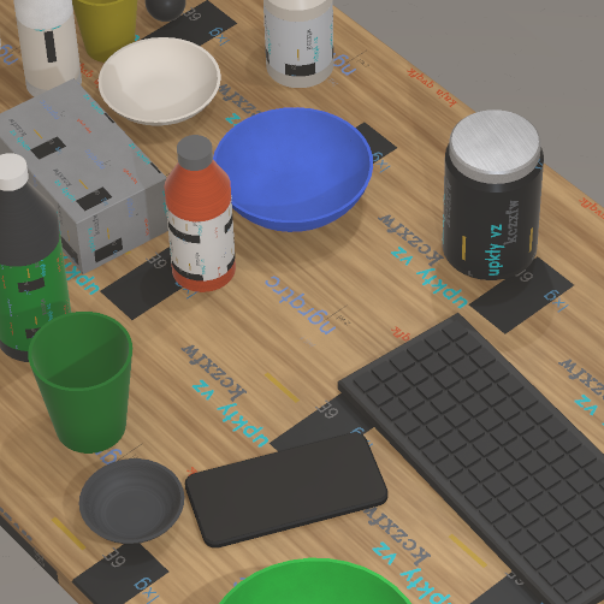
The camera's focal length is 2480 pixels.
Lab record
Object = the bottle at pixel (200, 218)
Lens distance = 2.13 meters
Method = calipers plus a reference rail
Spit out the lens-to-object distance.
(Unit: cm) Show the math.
Depth ≈ 213.0 cm (as stated)
No estimate is needed, so the answer is 213.0 cm.
